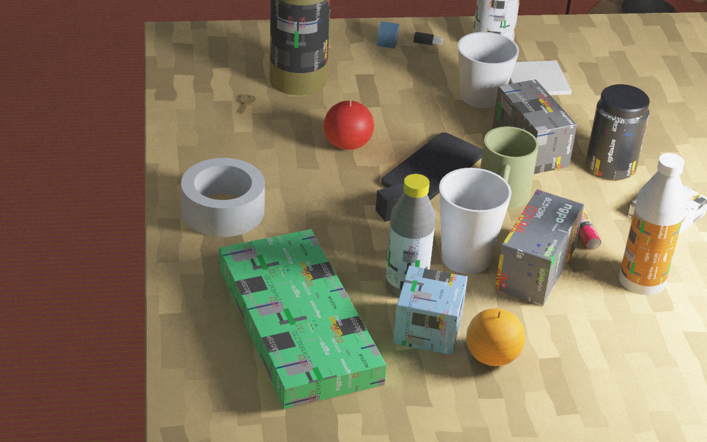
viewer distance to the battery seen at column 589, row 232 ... 5.8 ft
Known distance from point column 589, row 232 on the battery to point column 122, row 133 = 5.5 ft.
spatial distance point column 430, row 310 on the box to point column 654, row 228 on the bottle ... 1 ft
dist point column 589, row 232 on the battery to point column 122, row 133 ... 5.5 ft
